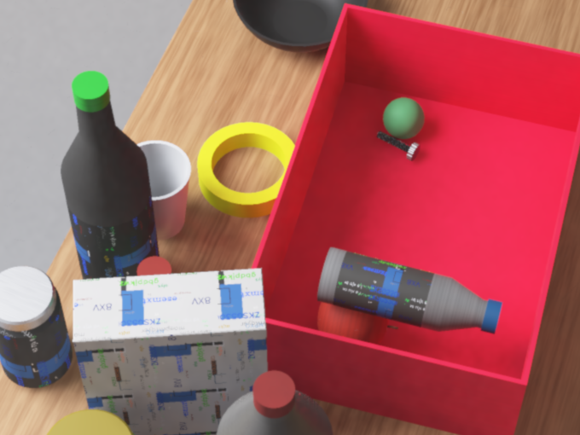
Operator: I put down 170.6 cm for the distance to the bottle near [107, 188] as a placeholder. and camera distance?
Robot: 133.3 cm
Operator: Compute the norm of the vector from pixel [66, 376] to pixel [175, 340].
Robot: 24.8 cm
